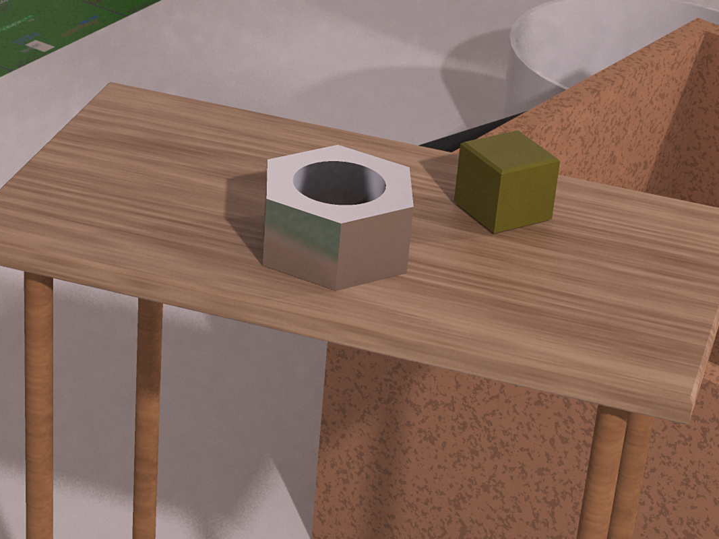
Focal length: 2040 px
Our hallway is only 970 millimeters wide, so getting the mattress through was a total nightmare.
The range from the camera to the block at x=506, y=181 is 558 millimeters.
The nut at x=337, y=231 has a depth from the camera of 525 millimeters.
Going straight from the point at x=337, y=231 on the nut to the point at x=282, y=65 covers 856 millimeters.
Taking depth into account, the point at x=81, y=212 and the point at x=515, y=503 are 334 millimeters apart.
